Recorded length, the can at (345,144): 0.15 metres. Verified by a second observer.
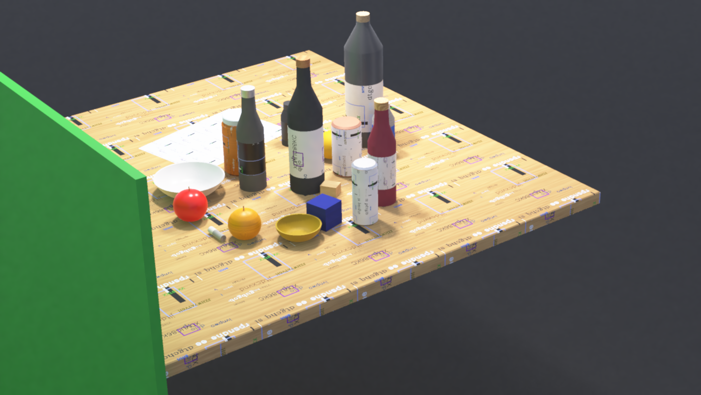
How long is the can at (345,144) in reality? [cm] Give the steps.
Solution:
Actual size = 15.0 cm (from the question)
There's nothing to calculate: the length is 15.0 cm.
